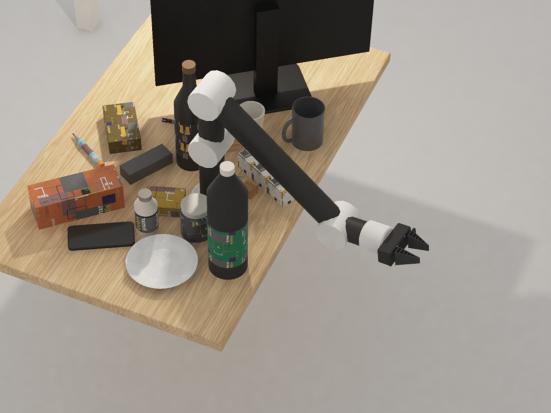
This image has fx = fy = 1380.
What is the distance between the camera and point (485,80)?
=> The camera is 14.7 ft from point (485,80).
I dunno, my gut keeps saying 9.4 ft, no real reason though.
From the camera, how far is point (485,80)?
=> The camera is 14.7 ft from point (485,80).
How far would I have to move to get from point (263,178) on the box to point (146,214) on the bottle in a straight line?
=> About 1 ft.
